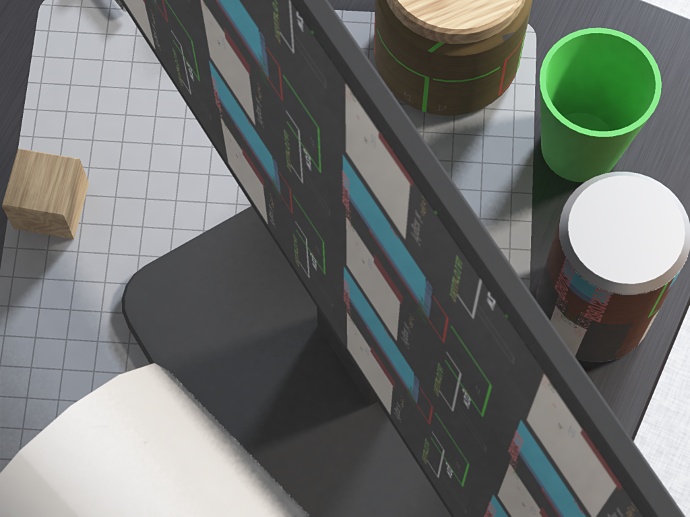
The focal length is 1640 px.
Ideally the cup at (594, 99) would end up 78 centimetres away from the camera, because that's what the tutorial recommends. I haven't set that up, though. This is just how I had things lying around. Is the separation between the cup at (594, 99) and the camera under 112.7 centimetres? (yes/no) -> yes
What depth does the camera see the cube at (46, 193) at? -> about 91.9 centimetres
